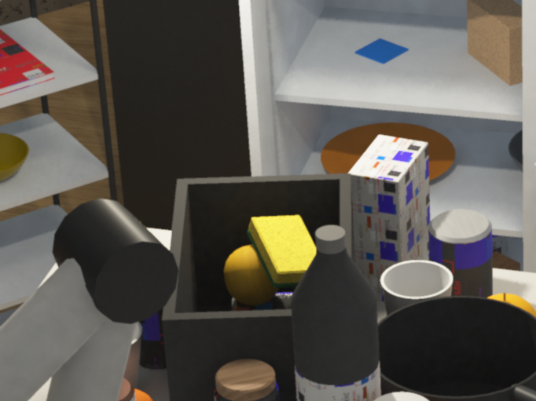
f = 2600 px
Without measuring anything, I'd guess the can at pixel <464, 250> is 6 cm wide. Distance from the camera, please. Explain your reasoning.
Physical size ≈ 7.3 cm
Opposite edges: (429, 253), (492, 253)
Size in the image = 492 − 429 = 63 px
Depth = focal length × physical size ÷ size in the image = 2600 × 7.3 ÷ 63 = 301.3 cm
